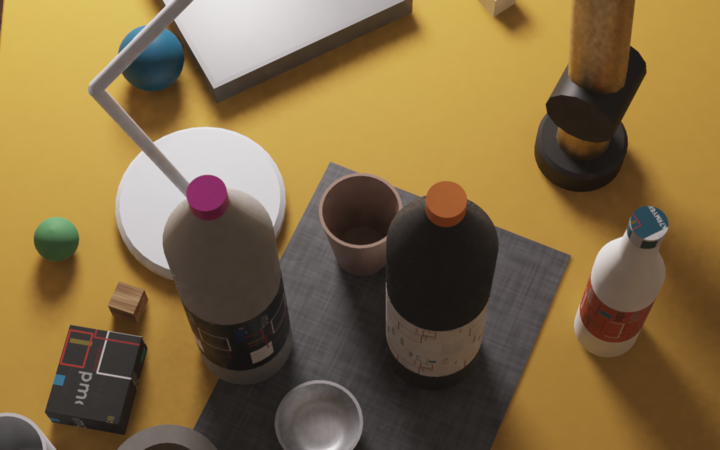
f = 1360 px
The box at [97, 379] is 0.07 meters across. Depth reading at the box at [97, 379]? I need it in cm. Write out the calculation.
Real size ≈ 7.0 cm (as stated)
Endpoints: (57, 369), (136, 389)
Apparent size = √((136 - 57)² + (389 - 369)²) = 81 px
Distance = focal length × real size / apparent size = 1360 × 7.0 / 81 = 117.5 cm
